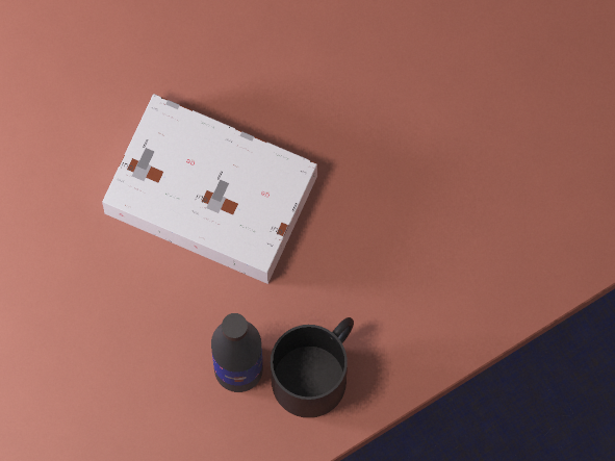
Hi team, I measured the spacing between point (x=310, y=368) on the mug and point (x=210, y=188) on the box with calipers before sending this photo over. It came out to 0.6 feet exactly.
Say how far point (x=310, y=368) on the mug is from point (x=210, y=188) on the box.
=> 0.6 feet
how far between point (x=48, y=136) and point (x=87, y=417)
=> 0.9 feet
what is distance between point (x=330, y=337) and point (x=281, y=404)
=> 0.3 feet
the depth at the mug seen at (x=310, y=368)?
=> 10.6 feet
